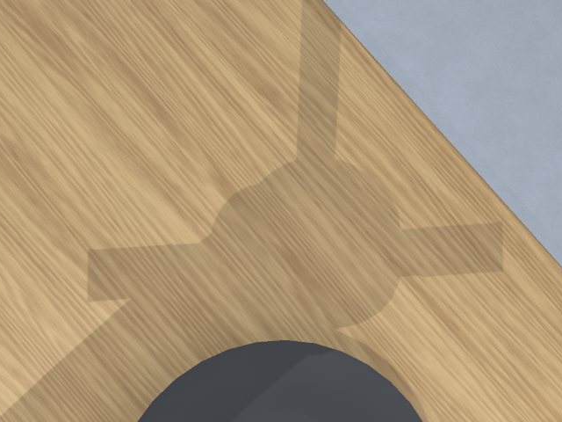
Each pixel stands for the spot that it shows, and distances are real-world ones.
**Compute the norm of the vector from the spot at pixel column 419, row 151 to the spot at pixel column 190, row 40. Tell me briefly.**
That's roughly 13.3 centimetres.

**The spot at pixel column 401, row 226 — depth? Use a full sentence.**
The spot at pixel column 401, row 226 sits about 31.2 centimetres away.

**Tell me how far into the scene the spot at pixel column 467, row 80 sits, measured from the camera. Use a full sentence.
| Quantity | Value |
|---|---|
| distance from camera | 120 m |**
I think there's been a mix-up: it looks like 122 centimetres, not 120 m.

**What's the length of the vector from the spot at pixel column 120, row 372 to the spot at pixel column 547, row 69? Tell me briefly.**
Close to 120.8 centimetres.

